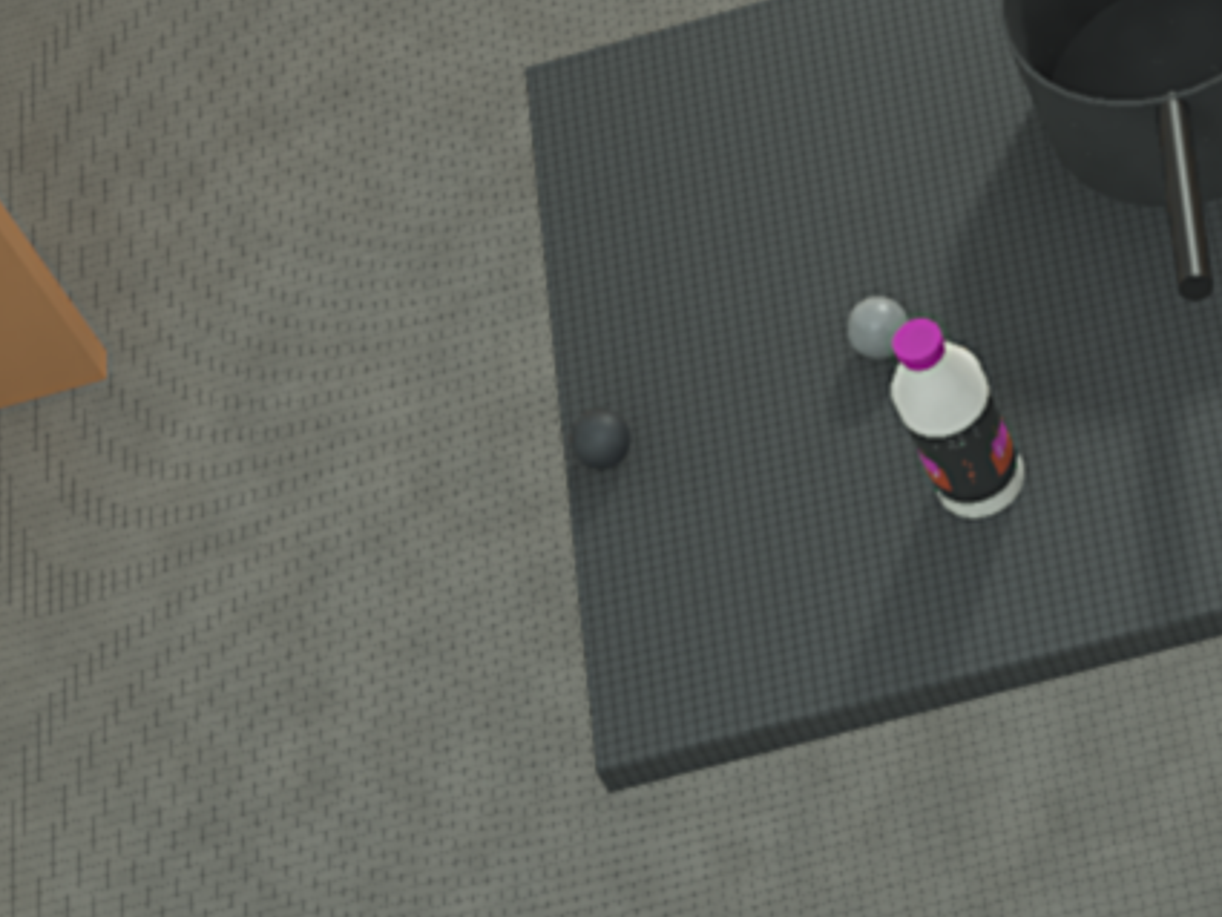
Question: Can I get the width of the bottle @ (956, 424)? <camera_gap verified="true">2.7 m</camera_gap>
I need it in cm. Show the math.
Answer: Depth = 270.0 cm (as stated)
Endpoints: (913, 435), (994, 397)
Apparent span = √((994 - 913)² + (435 - 397)²) = 89 px
Focal length ≈ 4400 px
True span = depth × apparent span / focal length = 270.0 × 89 / 4400 = 5.5 cm
